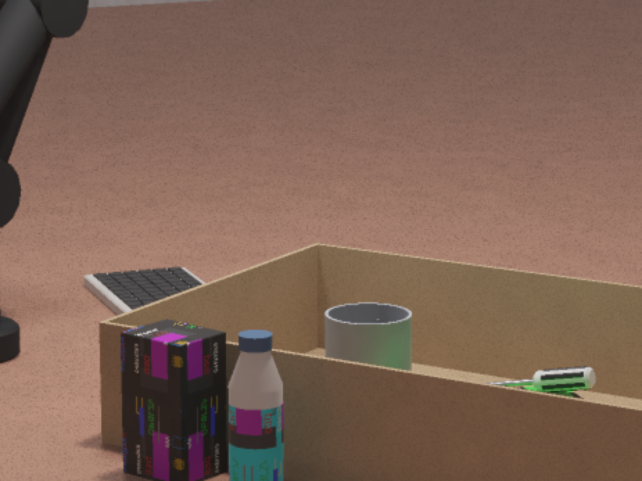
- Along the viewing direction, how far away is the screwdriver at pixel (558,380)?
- Roughly 2.28 m.
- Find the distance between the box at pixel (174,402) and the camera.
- Roughly 2.1 m.
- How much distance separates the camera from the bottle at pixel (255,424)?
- Roughly 2.04 m.
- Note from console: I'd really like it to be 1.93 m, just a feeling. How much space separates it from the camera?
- Roughly 2.04 m.
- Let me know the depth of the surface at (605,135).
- Roughly 3.89 m.
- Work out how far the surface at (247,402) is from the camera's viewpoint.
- Roughly 2.03 m.
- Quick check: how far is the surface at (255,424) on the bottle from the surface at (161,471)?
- Roughly 0.13 m.
